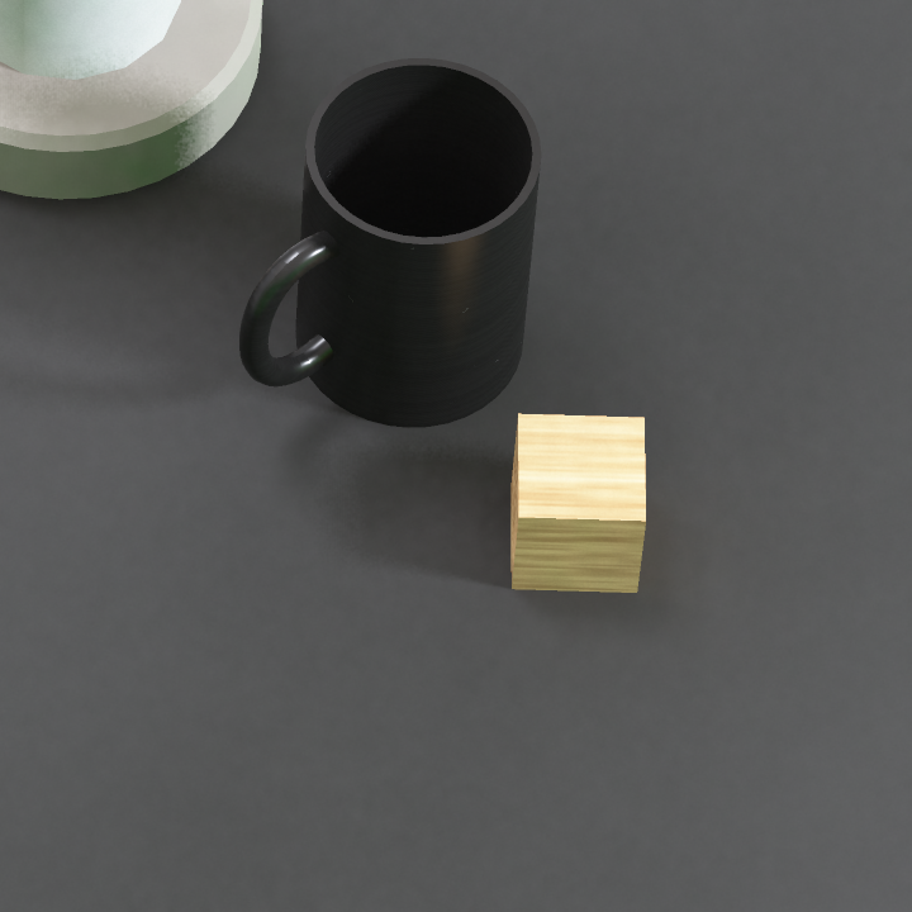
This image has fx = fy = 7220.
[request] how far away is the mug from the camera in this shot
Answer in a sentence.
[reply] The mug sits about 2.42 metres away.
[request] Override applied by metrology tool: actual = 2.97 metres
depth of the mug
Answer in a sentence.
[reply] The camera is 2.97 metres from the mug.
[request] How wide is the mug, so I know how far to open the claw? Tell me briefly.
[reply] 0.1 metres
